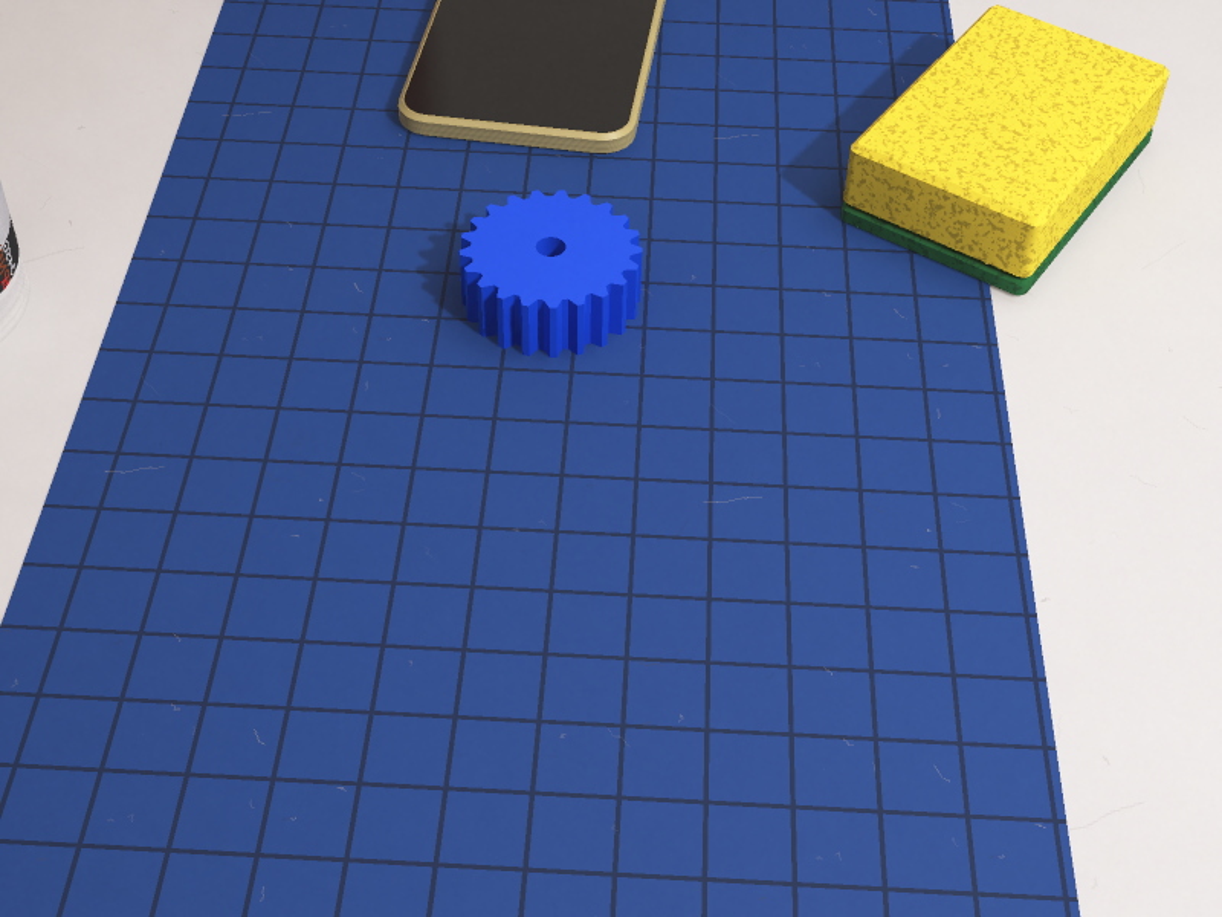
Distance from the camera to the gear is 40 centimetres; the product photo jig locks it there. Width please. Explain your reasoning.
Distance from the camera ≈ 40.0 cm (as stated)
Opposite edges: (460, 273), (640, 273)
Size in pixels = 640 − 460 = 180 px
Focal length ≈ 1800 px
Physical size = distance from the camera × size in pixels / focal length = 40.0 × 180 / 1800 = 4.0 cm
